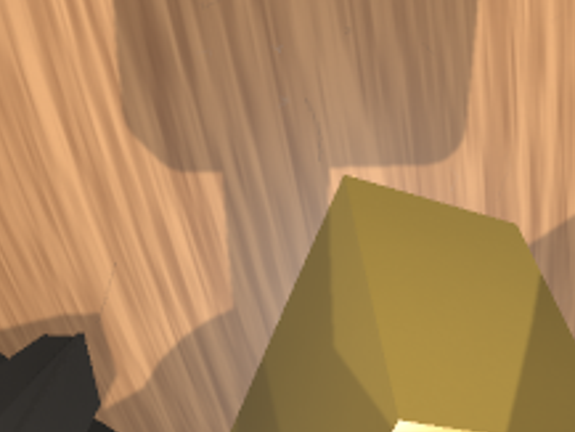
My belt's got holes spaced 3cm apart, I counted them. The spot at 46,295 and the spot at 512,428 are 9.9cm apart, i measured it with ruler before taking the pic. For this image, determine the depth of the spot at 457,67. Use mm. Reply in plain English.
Seen from the camera, the spot at 457,67 lies at a depth of 137 millimetres.
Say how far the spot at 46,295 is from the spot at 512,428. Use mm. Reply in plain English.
The straight-line distance between the spot at 46,295 and the spot at 512,428 is 99 millimetres.
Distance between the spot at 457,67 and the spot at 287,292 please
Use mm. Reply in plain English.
The spot at 457,67 and the spot at 287,292 are 58 millimetres apart.
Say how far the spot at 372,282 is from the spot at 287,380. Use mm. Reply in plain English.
The Euclidean distance from the spot at 372,282 to the spot at 287,380 measures 38 millimetres.
